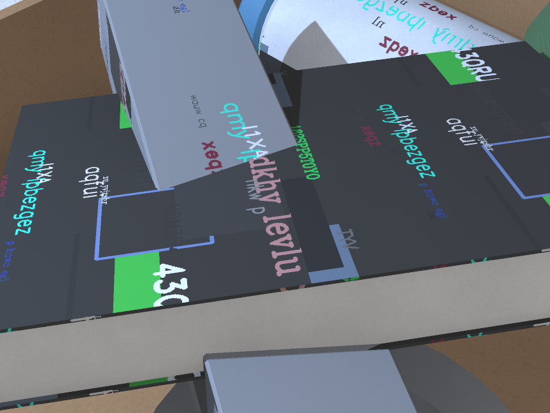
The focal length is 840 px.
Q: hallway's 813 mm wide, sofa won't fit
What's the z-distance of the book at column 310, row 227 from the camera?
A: Around 209 mm.
